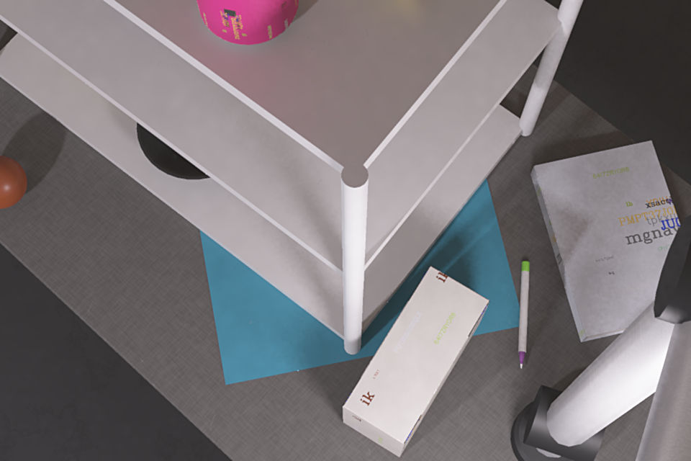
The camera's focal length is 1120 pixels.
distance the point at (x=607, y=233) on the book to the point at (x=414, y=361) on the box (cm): 27.1
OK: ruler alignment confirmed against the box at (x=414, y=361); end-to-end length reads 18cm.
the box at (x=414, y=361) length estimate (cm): 18
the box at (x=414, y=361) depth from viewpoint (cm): 107.3
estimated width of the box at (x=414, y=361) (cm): 7
